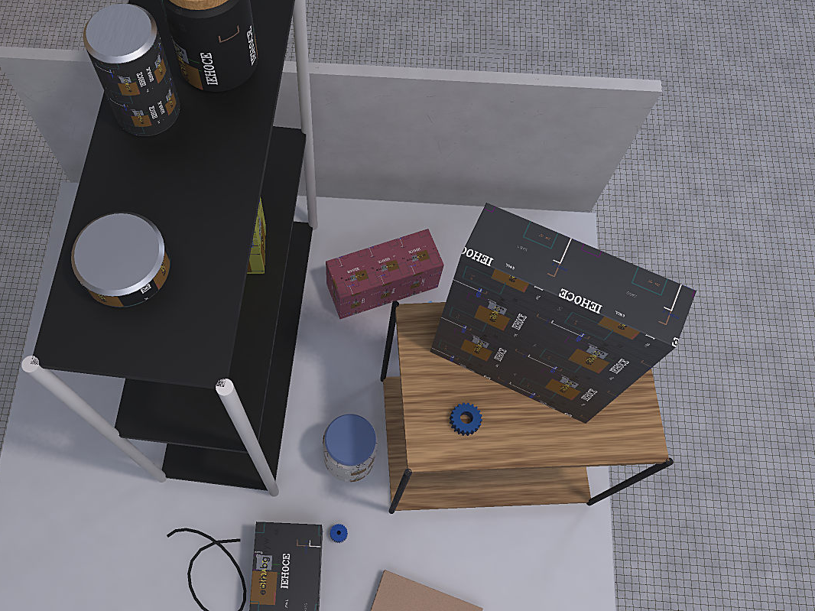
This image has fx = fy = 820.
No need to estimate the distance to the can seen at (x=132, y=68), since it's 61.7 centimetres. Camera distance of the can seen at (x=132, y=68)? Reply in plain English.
The stated value is 61.7 centimetres.
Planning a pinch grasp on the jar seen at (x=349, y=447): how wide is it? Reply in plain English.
6.3 centimetres wide.
